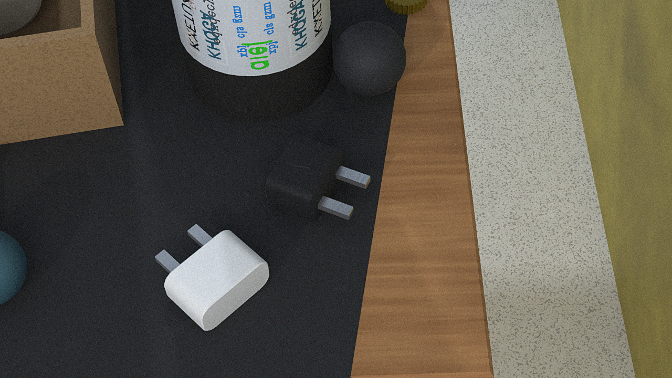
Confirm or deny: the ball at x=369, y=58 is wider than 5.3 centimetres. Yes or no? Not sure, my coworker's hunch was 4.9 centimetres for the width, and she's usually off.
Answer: no
